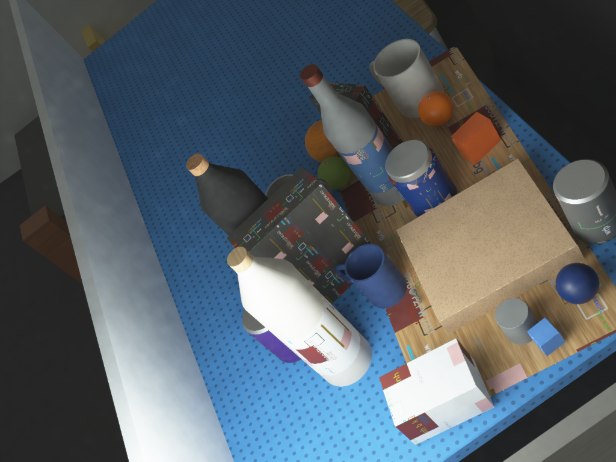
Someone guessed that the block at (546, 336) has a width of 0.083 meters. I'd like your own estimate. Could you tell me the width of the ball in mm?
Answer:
55
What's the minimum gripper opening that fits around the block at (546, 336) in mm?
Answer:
33
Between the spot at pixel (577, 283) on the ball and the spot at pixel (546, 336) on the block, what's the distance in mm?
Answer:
81
